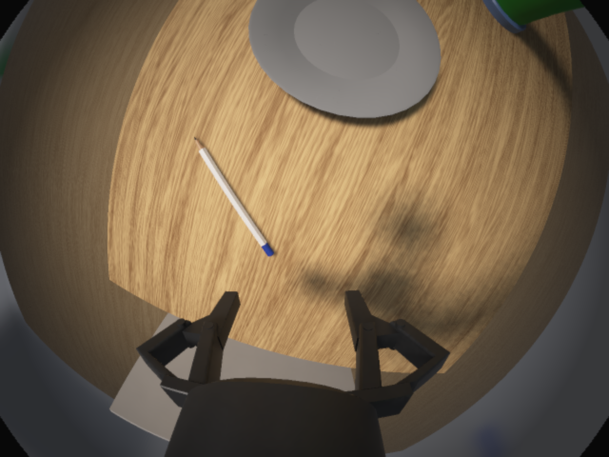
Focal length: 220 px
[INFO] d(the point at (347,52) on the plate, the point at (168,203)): 9 in
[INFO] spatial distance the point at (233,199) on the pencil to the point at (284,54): 6 in
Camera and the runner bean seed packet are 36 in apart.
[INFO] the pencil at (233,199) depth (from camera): 8 in
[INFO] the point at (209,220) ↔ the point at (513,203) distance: 15 in
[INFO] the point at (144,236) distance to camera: 8 in
